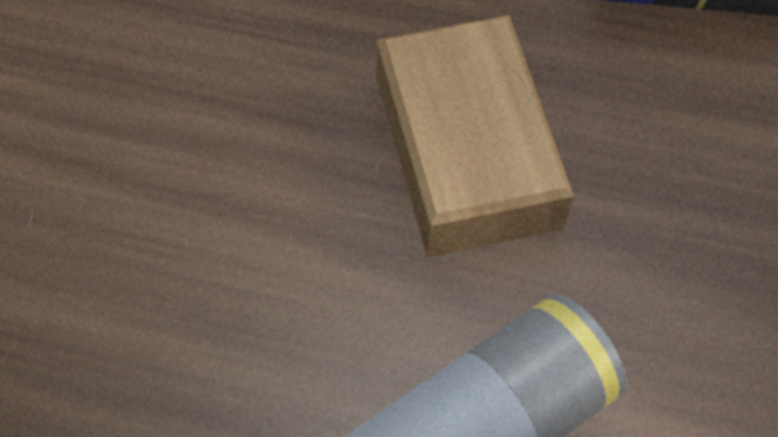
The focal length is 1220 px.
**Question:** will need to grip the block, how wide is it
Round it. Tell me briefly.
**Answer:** 3 centimetres

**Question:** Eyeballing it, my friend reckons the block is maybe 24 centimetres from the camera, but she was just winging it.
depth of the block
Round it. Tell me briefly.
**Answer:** Looks like 22 centimetres.

